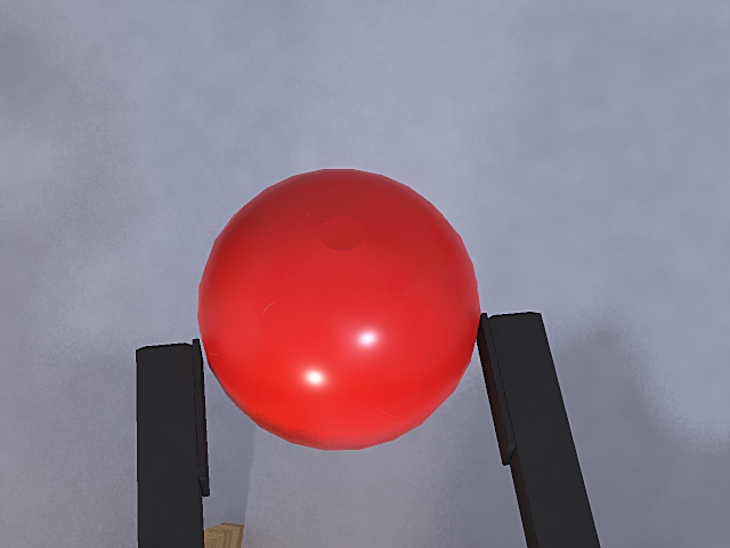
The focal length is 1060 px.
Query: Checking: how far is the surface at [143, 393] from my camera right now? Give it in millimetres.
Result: Somewhere near 251 mm.
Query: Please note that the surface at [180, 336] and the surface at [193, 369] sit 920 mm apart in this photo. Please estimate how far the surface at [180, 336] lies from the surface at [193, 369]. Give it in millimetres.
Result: The answer is 920 mm.
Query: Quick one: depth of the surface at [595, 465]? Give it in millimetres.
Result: Depth: 1148 mm.
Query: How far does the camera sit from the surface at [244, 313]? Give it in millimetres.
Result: That's 252 mm.
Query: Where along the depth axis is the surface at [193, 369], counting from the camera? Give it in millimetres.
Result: 269 mm from the camera.
